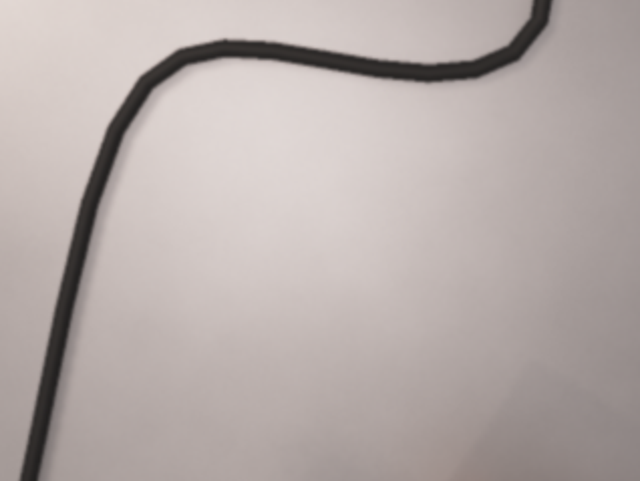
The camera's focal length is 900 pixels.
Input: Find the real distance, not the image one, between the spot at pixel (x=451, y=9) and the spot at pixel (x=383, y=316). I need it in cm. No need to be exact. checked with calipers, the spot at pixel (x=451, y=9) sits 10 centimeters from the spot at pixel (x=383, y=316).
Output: 10
